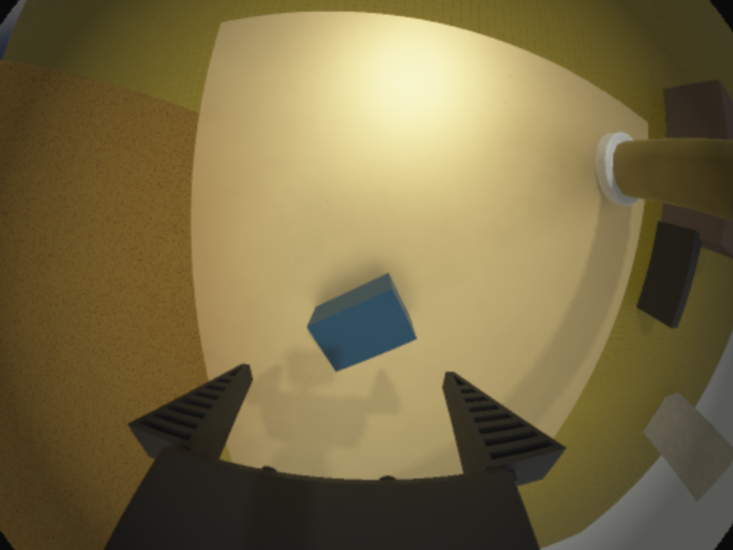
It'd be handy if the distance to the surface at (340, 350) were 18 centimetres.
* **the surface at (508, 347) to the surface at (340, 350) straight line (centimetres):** 20.1
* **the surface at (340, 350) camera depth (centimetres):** 23.9
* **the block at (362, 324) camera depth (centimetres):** 23.1
